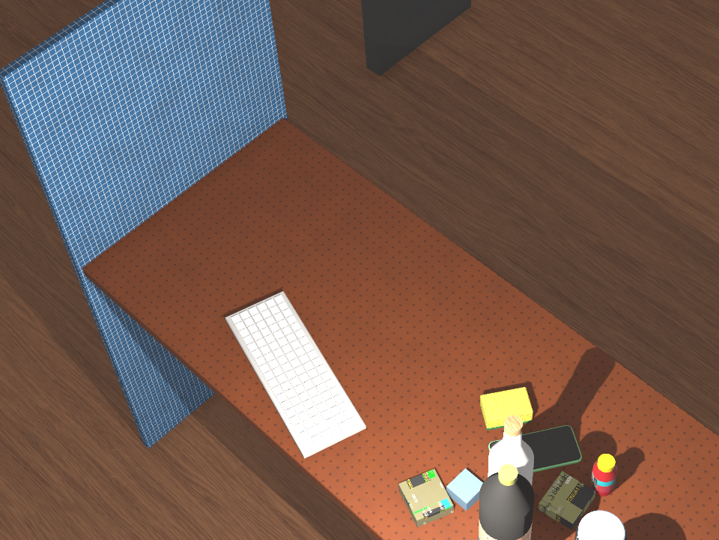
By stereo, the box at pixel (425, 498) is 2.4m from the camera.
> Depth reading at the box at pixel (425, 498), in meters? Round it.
2.4
